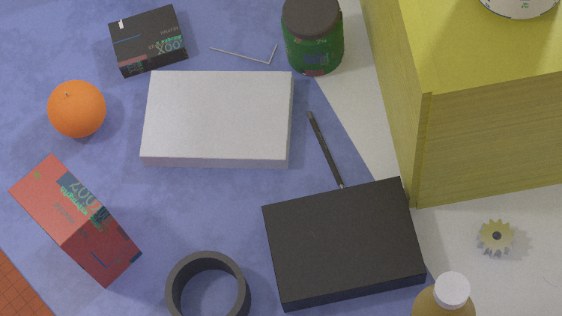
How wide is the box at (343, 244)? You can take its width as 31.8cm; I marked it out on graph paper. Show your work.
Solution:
Actual size = 31.8 cm (given)
No estimate is needed, so the answer is 31.8 cm.
